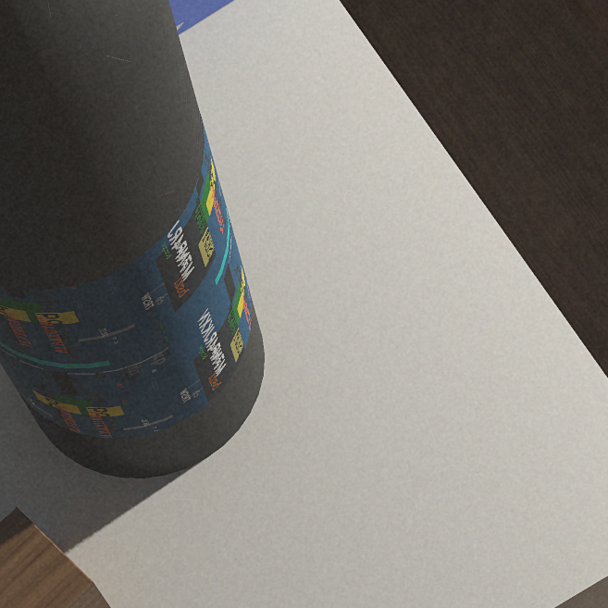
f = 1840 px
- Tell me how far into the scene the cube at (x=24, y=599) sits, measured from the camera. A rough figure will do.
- Its depth is about 60cm.
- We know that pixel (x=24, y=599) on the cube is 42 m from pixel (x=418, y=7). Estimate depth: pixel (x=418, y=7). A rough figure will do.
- About 91cm from the camera.
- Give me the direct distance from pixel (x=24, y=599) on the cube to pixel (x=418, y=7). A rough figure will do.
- 42 m can't be right. It looks like about 42cm.
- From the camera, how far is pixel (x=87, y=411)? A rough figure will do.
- Somewhere near 60cm.
